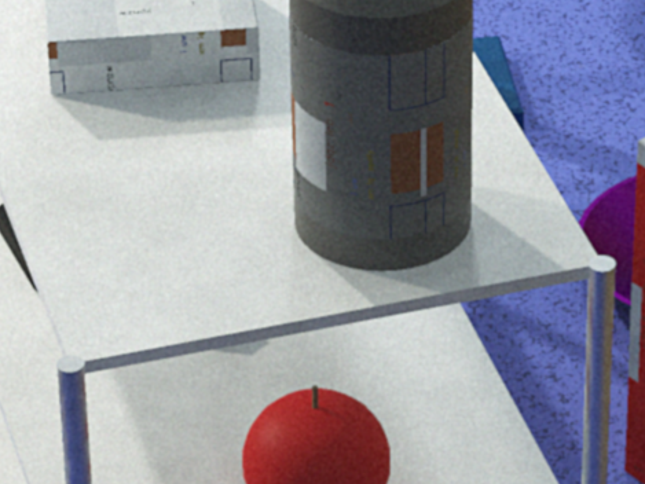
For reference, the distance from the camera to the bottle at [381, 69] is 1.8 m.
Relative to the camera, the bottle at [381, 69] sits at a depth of 1.8 m.
